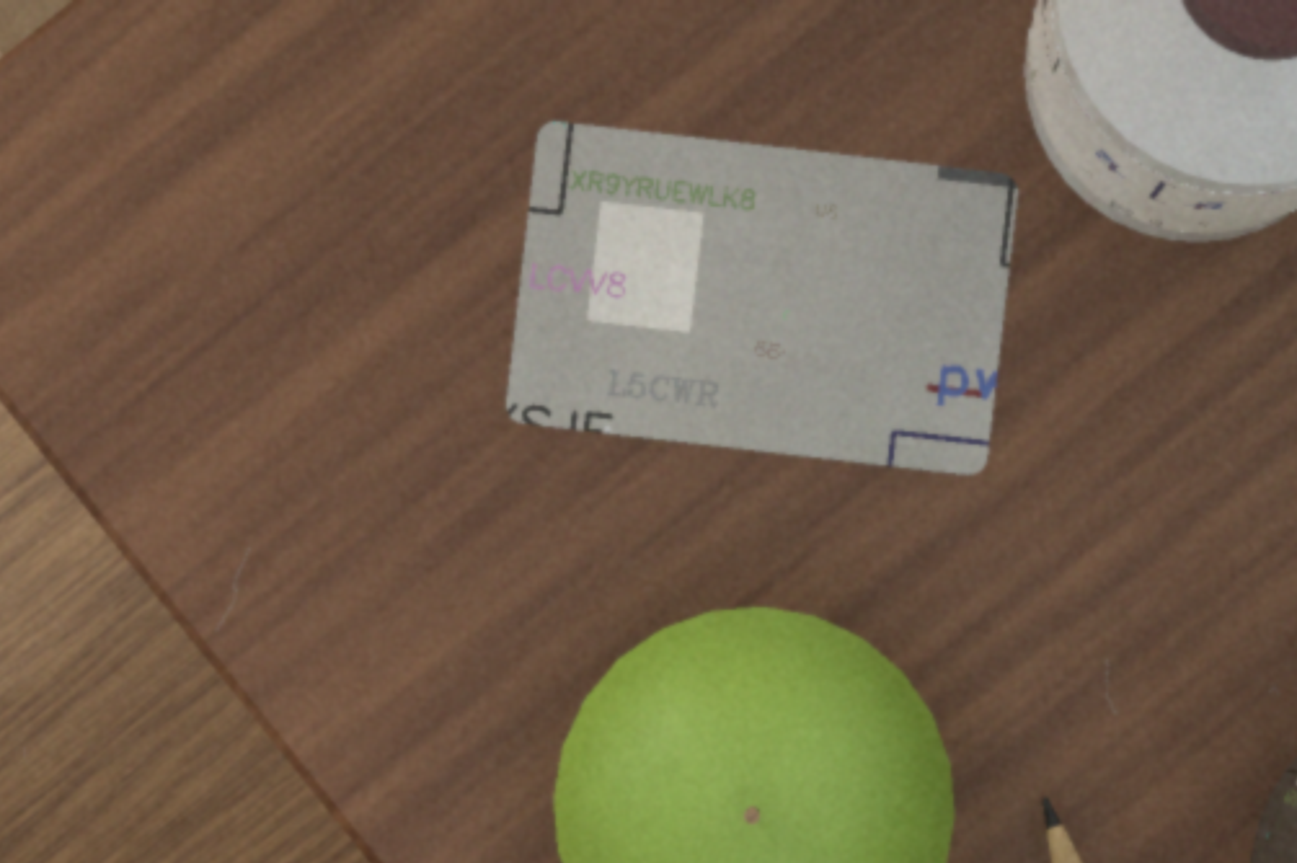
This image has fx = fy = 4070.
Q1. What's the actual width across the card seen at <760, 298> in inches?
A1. Approx. 2.1 inches.

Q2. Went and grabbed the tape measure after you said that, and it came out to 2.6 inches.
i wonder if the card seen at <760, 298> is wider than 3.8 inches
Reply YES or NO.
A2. NO.

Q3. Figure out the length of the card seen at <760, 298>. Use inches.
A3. Approx. 4.1 inches.

